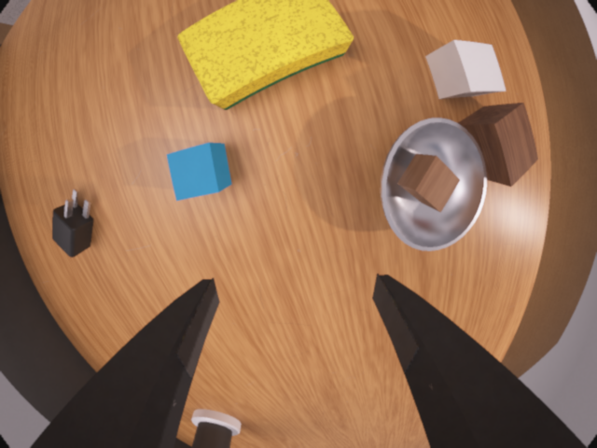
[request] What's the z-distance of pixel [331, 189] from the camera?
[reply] 163 mm
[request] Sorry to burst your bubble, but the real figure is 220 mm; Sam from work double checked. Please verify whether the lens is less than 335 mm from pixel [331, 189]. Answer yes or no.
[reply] Yes
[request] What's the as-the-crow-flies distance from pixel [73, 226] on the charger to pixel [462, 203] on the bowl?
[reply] 466 mm
